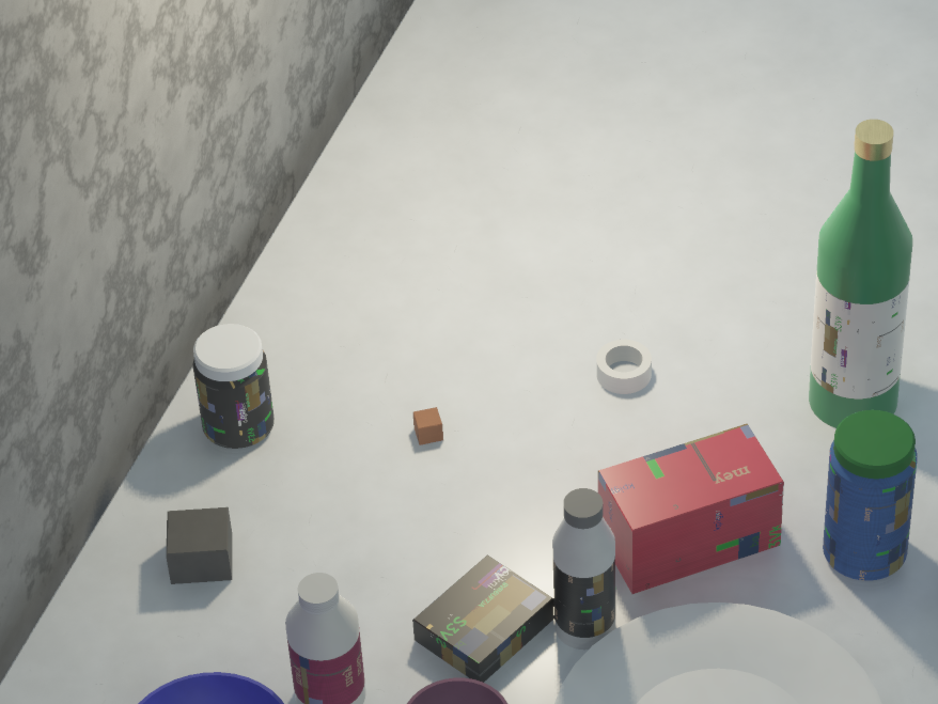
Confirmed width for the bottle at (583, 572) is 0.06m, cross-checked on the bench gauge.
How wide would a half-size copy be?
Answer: That would be 0.03m.
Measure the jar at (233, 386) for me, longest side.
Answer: It's 0.13m long.
